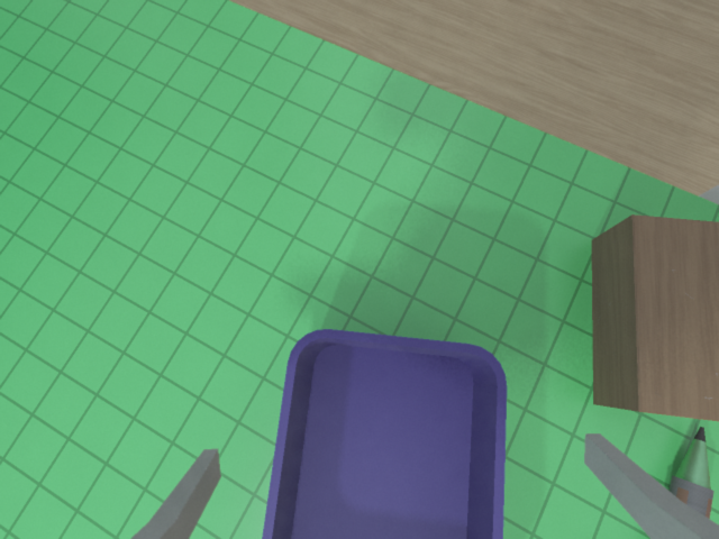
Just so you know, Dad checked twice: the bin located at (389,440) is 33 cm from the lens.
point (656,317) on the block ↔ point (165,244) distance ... 39.7 cm
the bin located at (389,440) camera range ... 33 cm
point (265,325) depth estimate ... 36.1 cm
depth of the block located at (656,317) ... 28.5 cm
